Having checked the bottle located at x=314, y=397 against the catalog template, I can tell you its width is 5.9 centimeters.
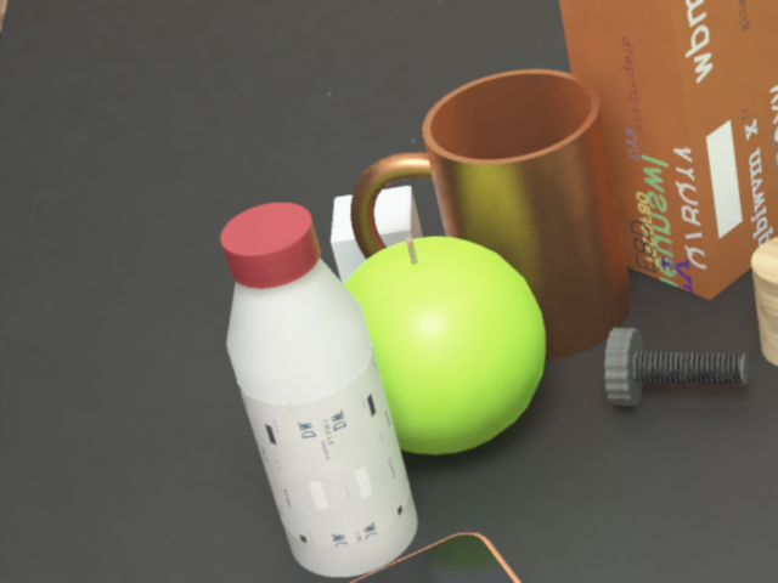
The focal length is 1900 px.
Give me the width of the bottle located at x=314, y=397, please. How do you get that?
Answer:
True size ~ 5.9 cm (given)
Answer: 5.9 cm
